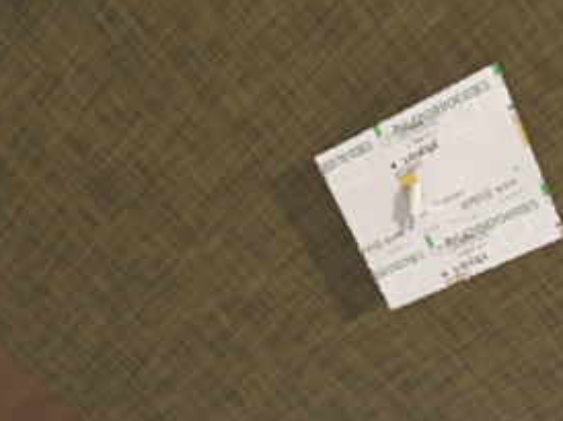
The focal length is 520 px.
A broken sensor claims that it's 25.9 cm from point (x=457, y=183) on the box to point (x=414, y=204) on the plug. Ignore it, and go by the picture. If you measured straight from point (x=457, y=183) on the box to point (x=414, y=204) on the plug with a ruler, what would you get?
~3.6 cm

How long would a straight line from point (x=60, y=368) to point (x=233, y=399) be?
~17.9 cm

